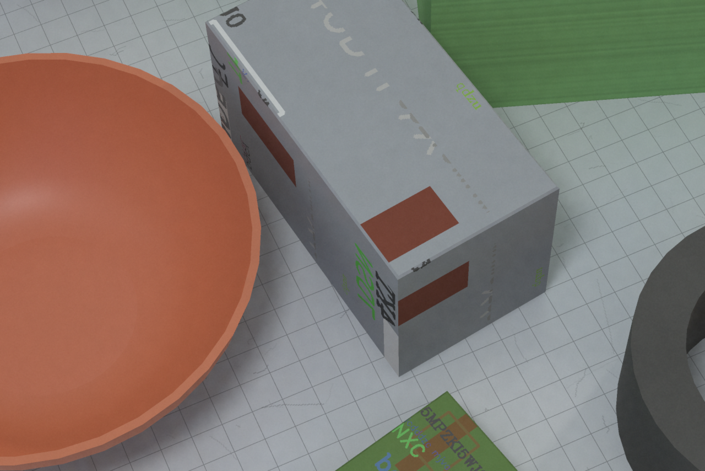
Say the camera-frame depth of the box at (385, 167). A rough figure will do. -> Roughly 23 inches.
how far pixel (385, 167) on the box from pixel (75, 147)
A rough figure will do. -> Around 5 inches.
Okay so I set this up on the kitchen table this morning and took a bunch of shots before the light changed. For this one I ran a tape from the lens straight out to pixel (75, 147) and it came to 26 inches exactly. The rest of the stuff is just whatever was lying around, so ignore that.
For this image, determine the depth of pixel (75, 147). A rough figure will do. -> That's 26 inches.
